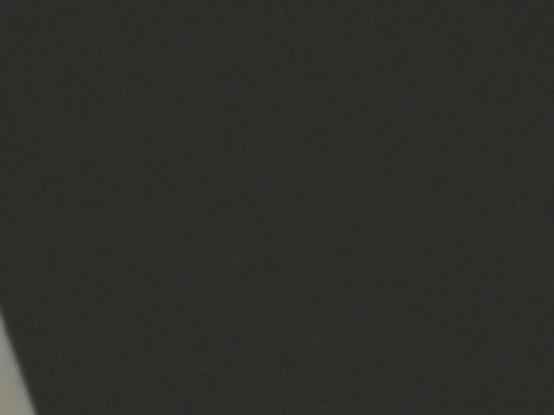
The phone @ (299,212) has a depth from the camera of 6.7 inches.
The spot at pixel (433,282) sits 6.7 inches from the camera.
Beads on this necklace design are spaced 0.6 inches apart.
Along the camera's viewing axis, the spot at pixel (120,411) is 7.2 inches out.
